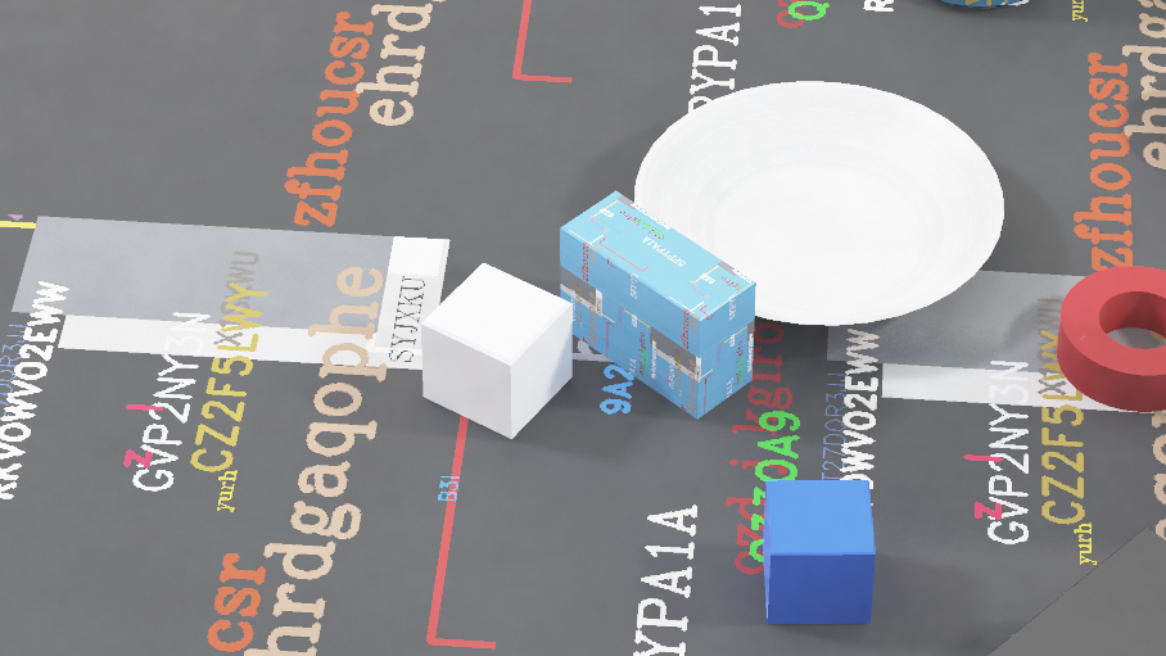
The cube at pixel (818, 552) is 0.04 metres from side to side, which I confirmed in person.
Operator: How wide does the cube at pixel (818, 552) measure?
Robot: 0.04 metres
